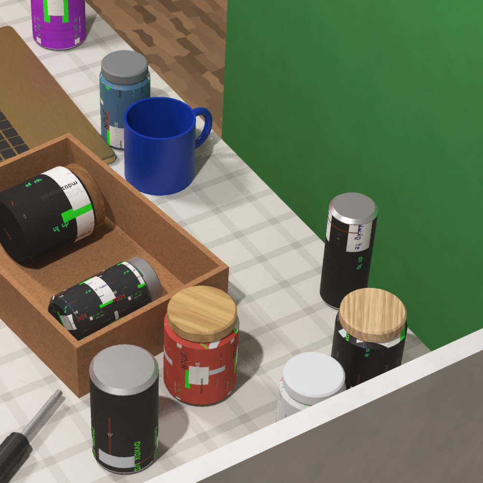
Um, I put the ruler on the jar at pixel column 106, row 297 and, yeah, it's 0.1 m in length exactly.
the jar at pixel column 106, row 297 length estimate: 0.1 m
